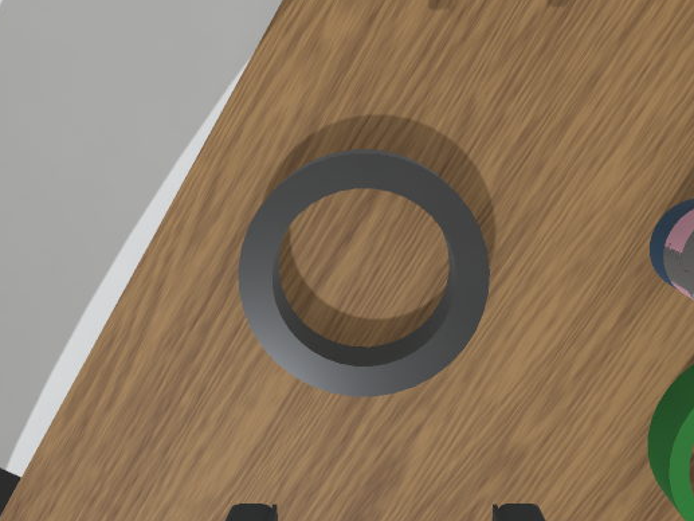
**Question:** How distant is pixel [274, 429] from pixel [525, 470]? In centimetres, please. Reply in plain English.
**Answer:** The distance is about 12.2 centimeters.

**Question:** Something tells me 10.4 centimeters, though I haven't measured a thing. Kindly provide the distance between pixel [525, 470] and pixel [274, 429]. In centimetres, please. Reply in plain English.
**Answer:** ~12.2 centimeters

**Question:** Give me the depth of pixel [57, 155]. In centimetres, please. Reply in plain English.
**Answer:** Somewhere near 30.1 centimeters.

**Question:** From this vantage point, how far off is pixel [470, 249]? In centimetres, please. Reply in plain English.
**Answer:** About 28.1 centimeters.

